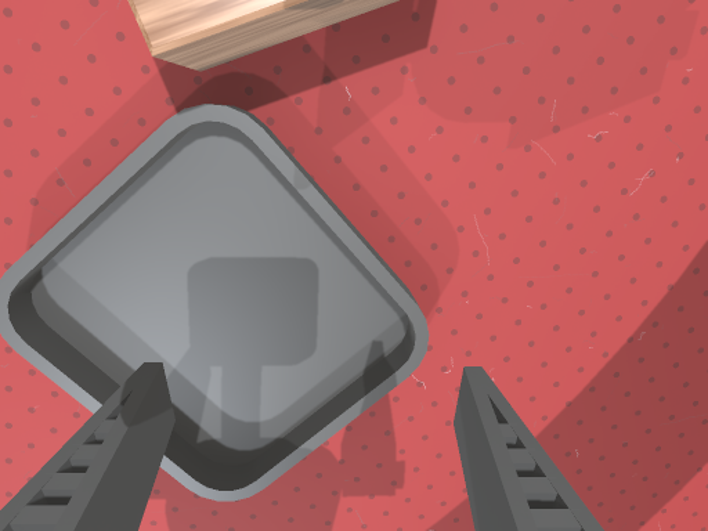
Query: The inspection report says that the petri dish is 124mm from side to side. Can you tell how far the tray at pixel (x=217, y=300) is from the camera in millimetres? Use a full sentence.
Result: The scene depth at the tray at pixel (x=217, y=300) is 205mm.
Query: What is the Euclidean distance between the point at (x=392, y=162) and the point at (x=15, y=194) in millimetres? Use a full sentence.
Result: The point at (x=392, y=162) and the point at (x=15, y=194) are 143mm apart.
